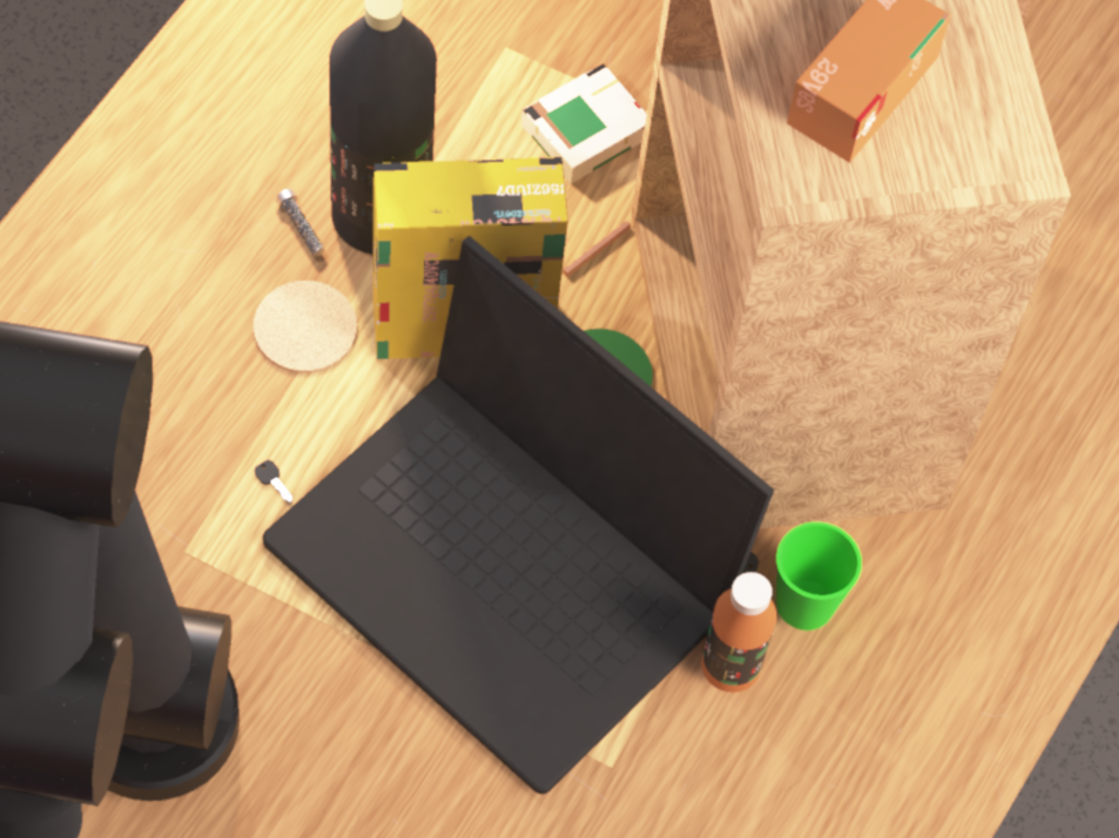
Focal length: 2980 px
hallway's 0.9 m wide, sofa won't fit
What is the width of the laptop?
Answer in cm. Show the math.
Depth ≈ 245.3 cm
Opposite edges: (389, 419), (679, 661)
Span in pixels = √((679 - 389)² + (661 - 419)²) = 378 px
Real span = depth × span in pixels / focal length = 245.3 × 378 / 2980 = 31.1 cm
